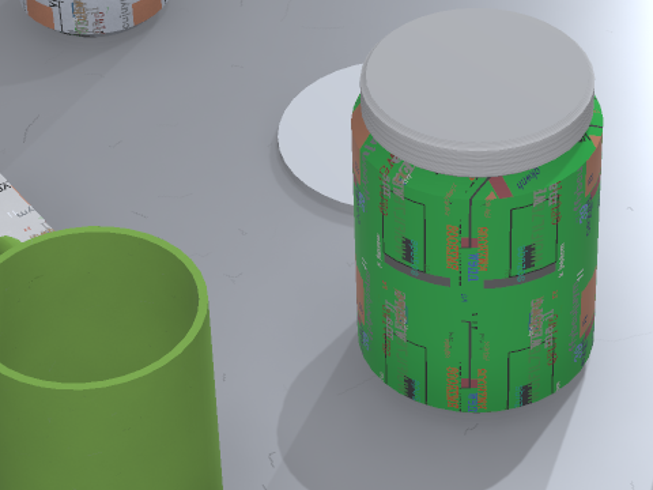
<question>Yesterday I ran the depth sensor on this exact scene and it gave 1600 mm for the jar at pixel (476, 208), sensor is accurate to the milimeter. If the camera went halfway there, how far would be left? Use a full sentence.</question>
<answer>That would be 800 mm.</answer>
